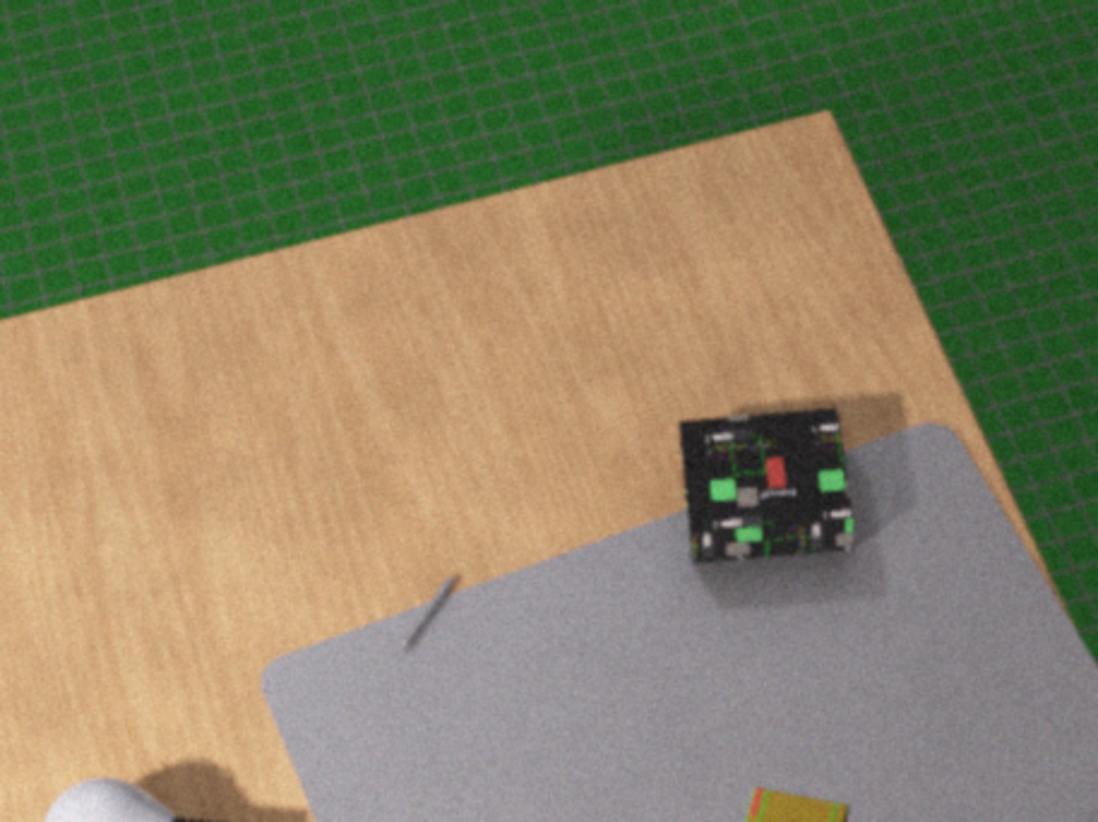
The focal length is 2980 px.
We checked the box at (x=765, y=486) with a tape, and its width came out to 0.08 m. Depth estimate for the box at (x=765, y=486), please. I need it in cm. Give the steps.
Physical size = 8.0 cm (as stated)
Opposite edges: (686, 492), (847, 478)
Apparent size = √((847 − 686)² + (492 − 478)²) = 162 px
Distance from the camera = focal length × physical size / apparent size = 2980 × 8.0 / 162 = 147.2 cm
